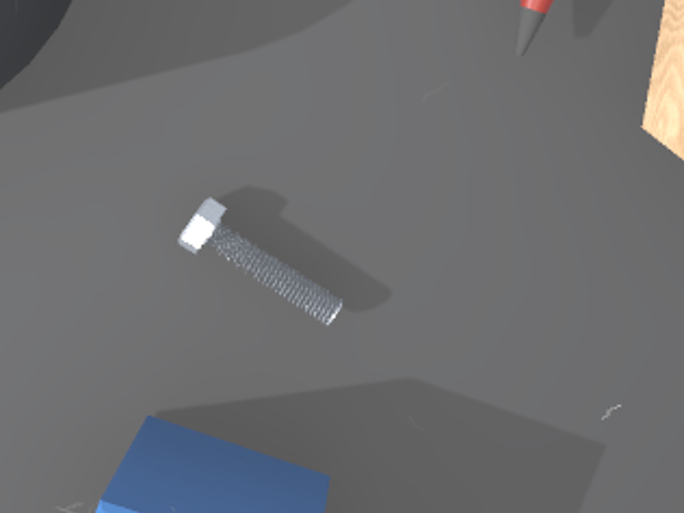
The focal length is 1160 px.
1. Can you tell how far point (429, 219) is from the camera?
roughly 0.222 m
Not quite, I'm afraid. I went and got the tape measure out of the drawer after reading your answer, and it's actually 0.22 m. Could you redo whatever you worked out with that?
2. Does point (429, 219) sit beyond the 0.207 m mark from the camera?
yep
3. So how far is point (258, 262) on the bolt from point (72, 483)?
roughly 0.061 m
